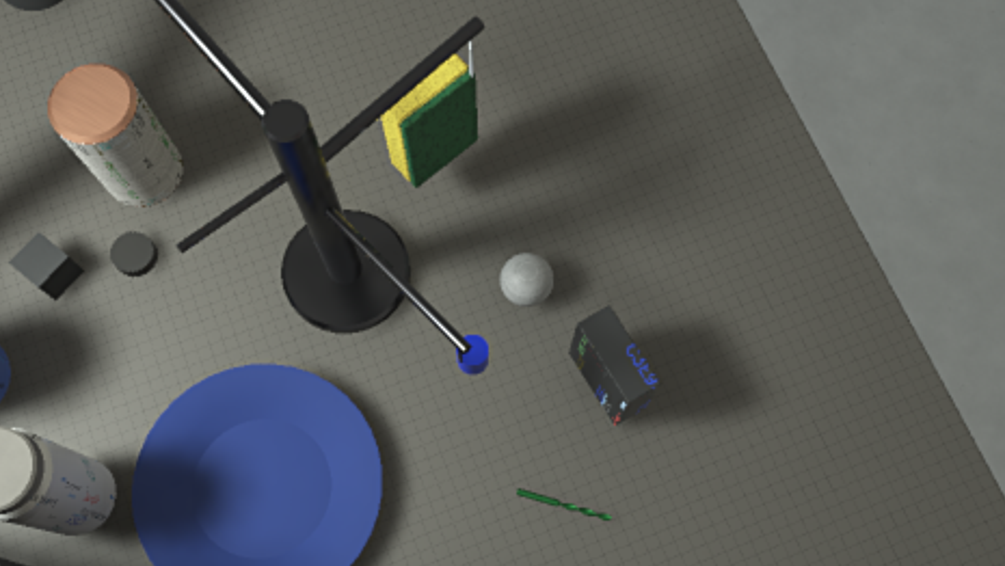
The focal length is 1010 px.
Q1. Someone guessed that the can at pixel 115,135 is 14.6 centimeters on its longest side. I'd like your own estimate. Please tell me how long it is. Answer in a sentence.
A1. The span of the can at pixel 115,135 along its longest direction is 12.7 centimeters.

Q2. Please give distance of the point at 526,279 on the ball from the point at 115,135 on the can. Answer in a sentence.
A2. Going straight from the point at 526,279 on the ball to the point at 115,135 on the can covers 32.2 centimeters.

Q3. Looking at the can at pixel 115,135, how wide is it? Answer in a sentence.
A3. The true width of the can at pixel 115,135 is 6.3 centimeters.

